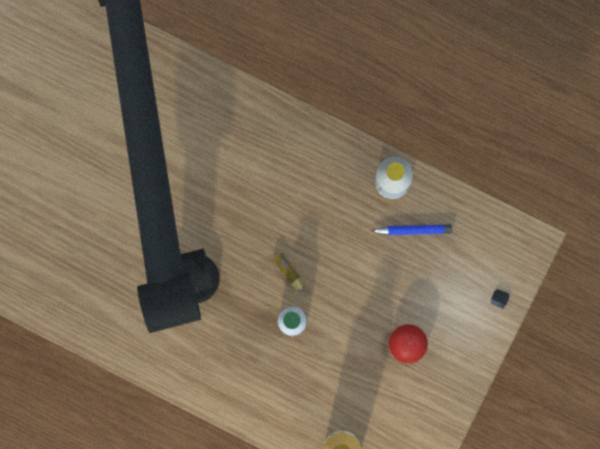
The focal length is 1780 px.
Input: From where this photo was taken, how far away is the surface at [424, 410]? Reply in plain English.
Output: About 10.1 feet from the camera.
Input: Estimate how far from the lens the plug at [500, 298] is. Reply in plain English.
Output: It's about 10.1 feet away.
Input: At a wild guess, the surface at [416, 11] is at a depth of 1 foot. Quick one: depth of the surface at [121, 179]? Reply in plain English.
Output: The depth is 10.3 feet.
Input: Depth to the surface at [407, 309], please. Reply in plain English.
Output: I'd estimate 10.2 feet.
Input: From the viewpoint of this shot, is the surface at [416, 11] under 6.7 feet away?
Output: No
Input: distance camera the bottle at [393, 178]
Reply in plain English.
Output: That's 9.7 feet.
